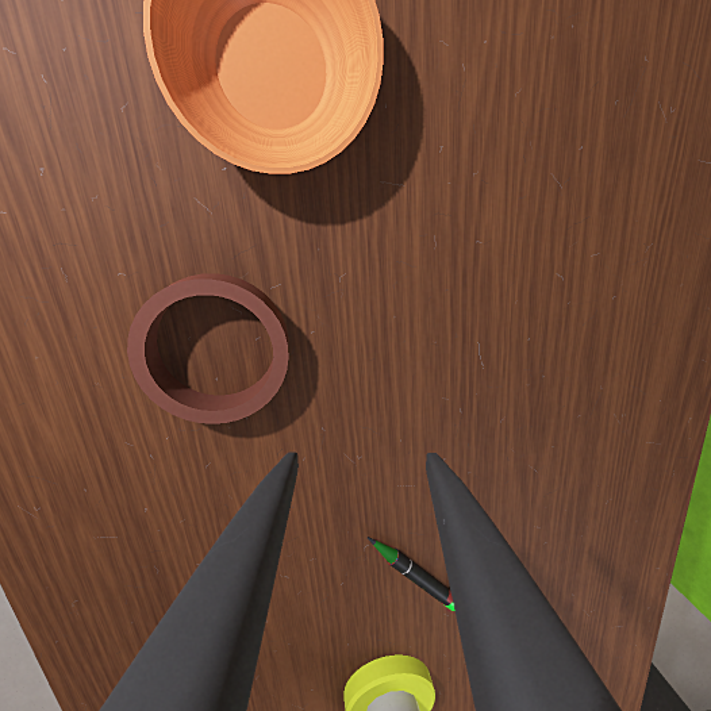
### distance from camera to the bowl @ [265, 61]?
0.22 metres

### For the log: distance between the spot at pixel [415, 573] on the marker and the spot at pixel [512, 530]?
0.099 metres

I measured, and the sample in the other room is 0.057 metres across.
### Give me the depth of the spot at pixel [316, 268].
0.265 metres

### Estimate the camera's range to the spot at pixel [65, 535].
0.302 metres

